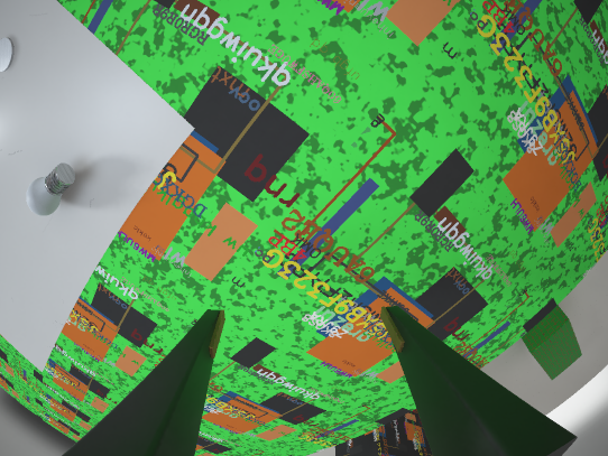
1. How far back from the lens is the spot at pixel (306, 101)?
Maybe 12 centimetres.
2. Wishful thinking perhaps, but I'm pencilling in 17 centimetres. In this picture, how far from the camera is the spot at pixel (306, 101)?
12 centimetres or so.
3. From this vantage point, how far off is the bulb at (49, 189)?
Maybe 11.9 centimetres.
